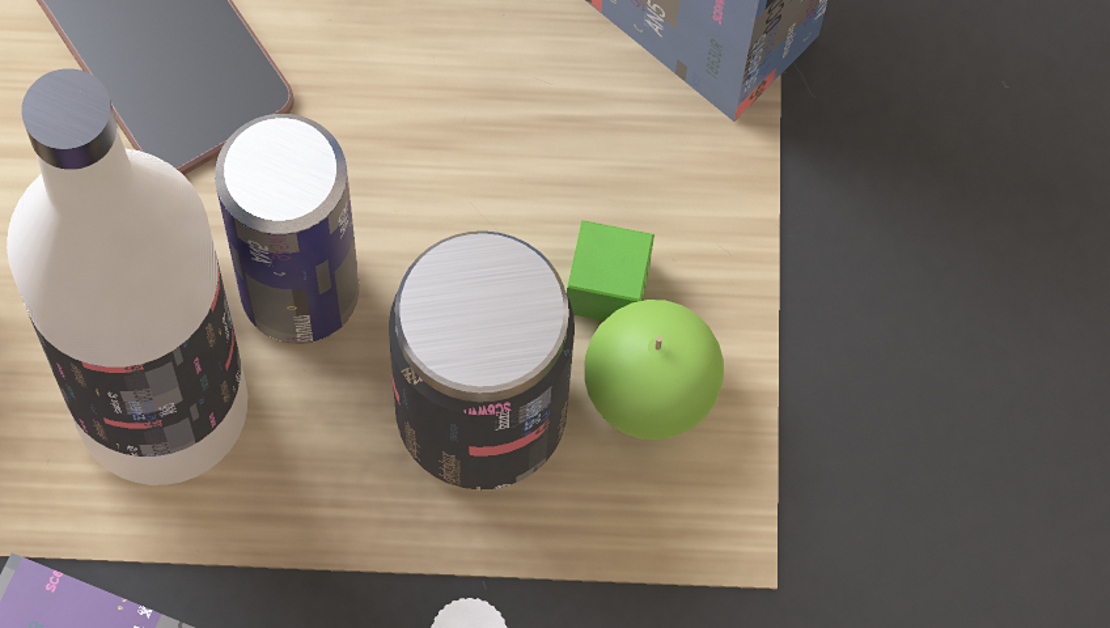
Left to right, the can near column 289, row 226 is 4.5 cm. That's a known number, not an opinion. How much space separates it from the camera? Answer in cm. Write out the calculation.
Actual size: about 4.5 cm (given)
Edge pixels: (228, 238), (351, 218)
Size in the image = sqrt((351 - 228)^2 + (238 - 218)^2) = 125 px
Focal length: about 2770 px
Distance from the camera = focal length * actual size / size in the image = 2770 * 4.5 / 125 = 99.7 cm
